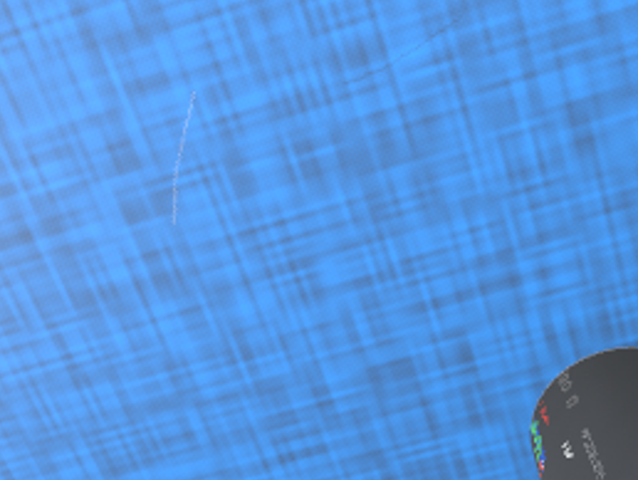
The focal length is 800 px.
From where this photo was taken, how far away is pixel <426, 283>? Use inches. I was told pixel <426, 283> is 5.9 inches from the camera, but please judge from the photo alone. Roughly 10.7 inches
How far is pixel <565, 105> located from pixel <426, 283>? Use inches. Roughly 2.9 inches
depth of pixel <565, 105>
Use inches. Roughly 9.7 inches
